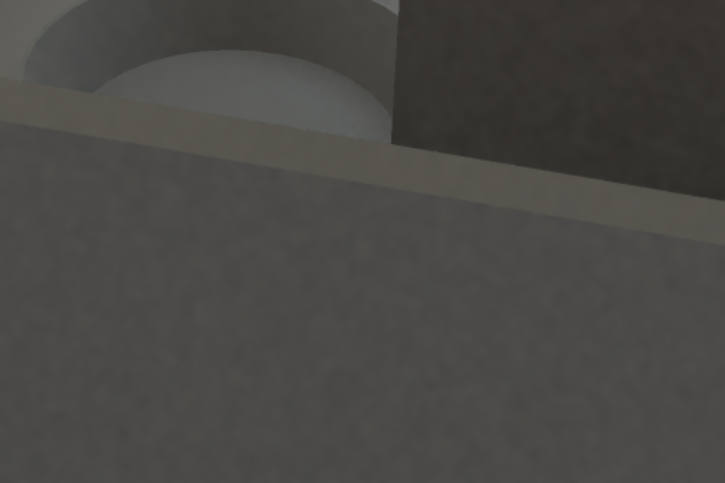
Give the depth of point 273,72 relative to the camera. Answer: ~165.1 cm
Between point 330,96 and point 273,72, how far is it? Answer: ~4.1 cm
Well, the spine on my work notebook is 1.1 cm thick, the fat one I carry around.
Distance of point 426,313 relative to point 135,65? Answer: ~88.1 cm
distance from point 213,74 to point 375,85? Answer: ~9.5 cm
